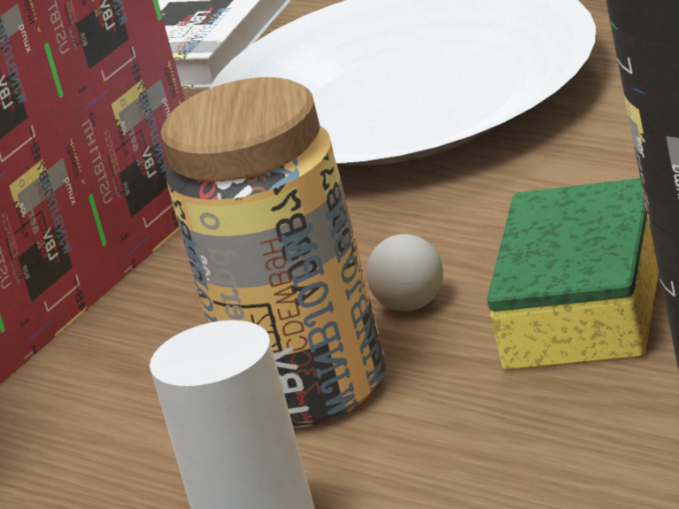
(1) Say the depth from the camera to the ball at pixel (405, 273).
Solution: 123.6cm
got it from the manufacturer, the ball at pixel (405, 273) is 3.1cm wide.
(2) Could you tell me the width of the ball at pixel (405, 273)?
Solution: 3.1cm
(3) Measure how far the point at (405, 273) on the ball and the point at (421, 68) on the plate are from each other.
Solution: 23.6cm
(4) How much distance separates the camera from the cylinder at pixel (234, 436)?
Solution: 110.4cm
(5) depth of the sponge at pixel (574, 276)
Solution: 119.6cm
